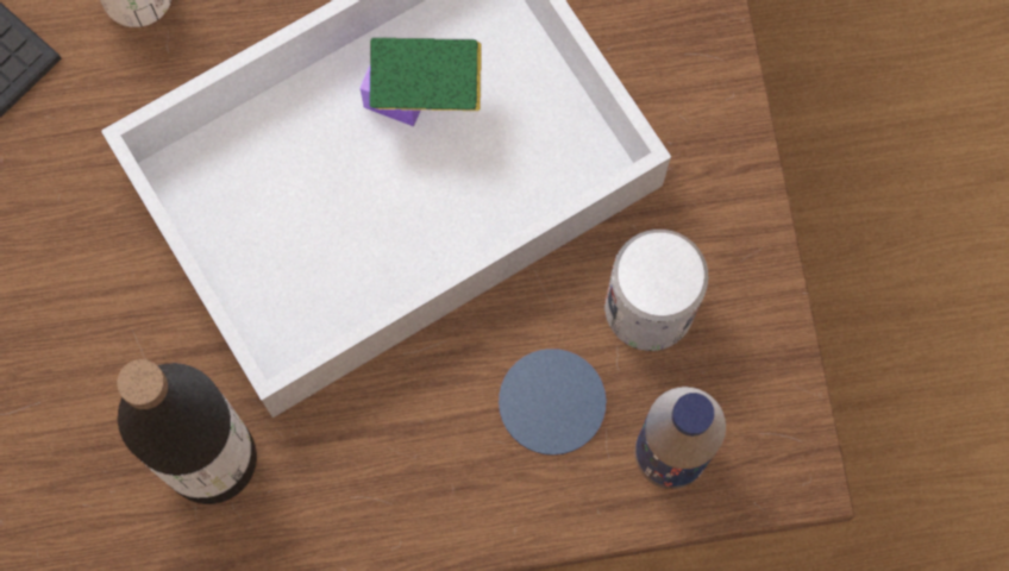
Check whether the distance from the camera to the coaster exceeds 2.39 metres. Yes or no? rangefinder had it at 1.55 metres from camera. no
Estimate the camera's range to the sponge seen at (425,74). 1.53 metres
